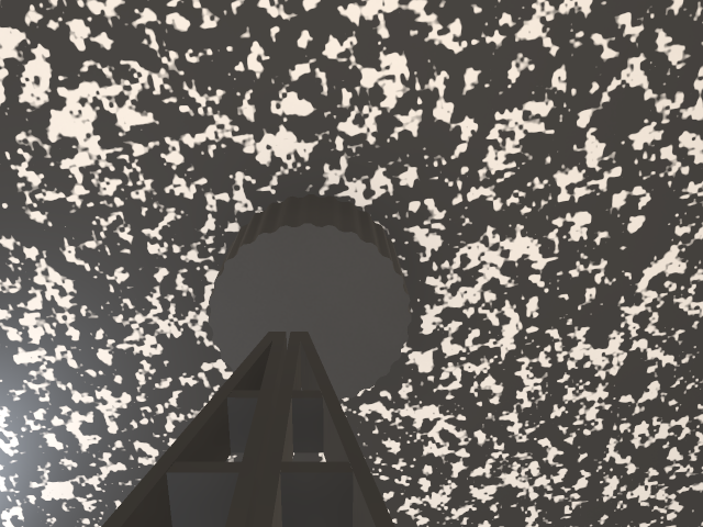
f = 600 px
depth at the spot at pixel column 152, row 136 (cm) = 16
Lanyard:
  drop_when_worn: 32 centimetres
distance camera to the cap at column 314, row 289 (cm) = 15
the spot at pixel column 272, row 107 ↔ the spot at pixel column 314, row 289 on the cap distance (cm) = 5
